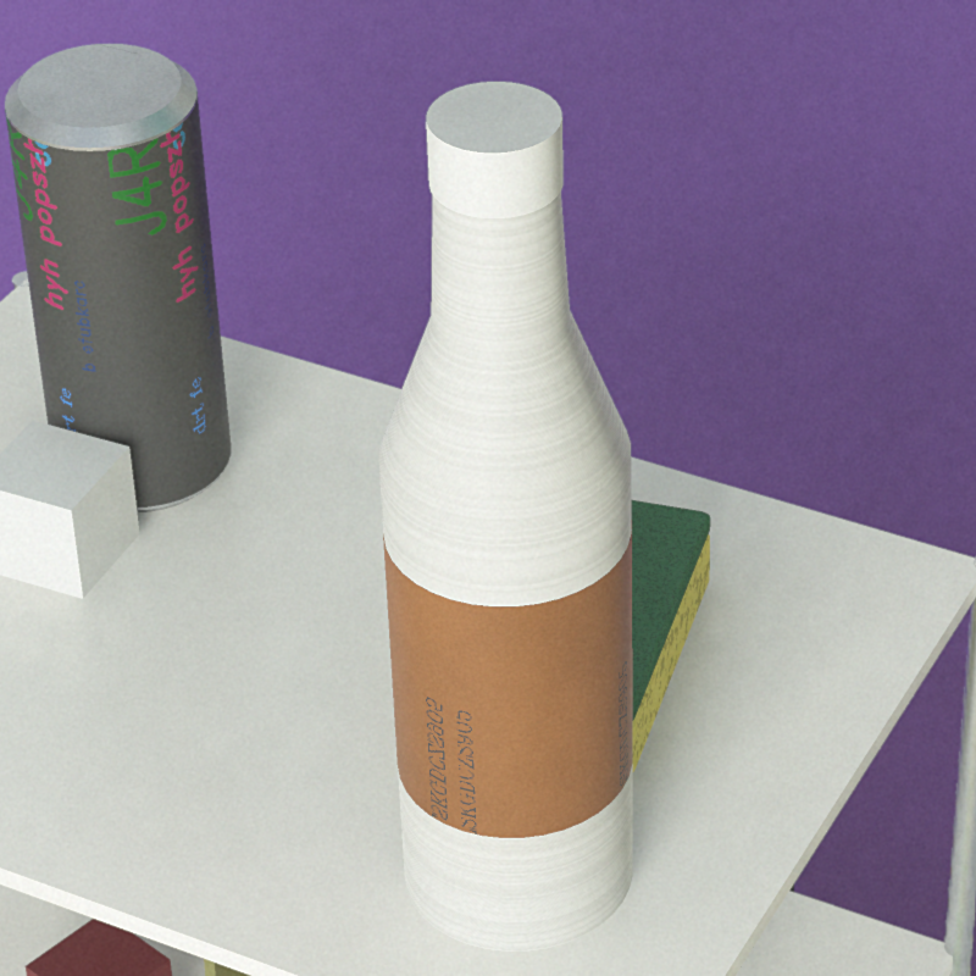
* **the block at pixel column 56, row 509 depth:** 38 in
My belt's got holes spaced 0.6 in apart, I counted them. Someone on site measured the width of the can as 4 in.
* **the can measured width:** 4 in
